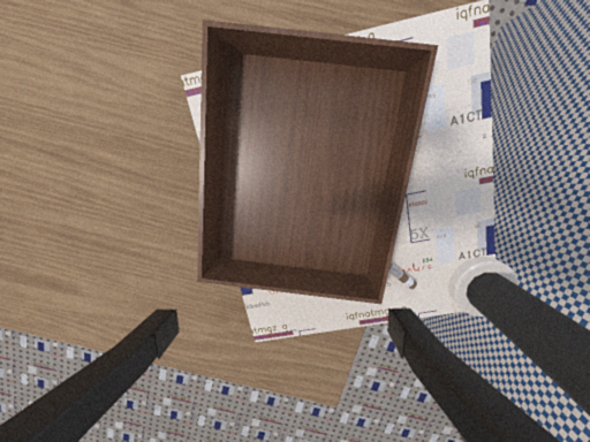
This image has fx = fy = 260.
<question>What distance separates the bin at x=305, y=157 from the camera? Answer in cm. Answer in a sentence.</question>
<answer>The bin at x=305, y=157 sits about 36 centimeters away.</answer>
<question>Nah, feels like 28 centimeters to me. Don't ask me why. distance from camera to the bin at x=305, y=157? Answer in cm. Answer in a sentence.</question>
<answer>That's 36 centimeters.</answer>
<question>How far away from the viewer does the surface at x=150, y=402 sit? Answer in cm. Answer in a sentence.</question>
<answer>I'd say 130 centimeters.</answer>
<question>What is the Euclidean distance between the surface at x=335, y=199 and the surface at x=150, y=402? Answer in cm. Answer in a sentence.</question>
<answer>My estimate is 153 centimeters.</answer>
